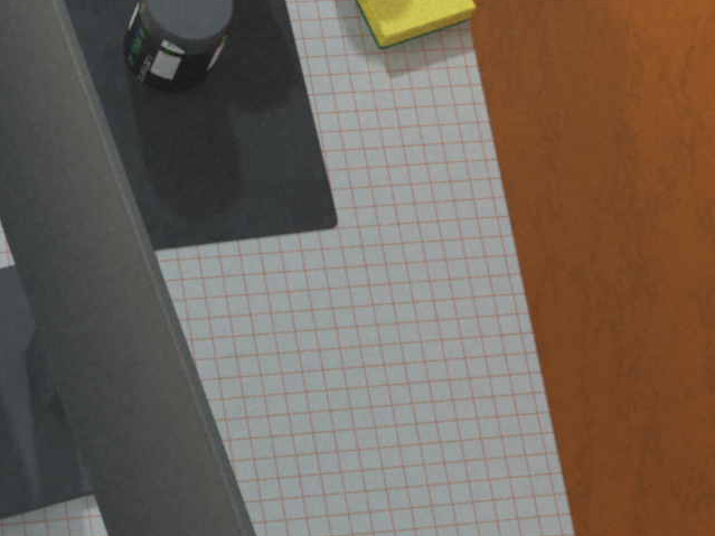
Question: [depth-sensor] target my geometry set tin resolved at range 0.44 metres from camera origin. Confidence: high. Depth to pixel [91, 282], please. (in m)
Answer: around 2.39 metres

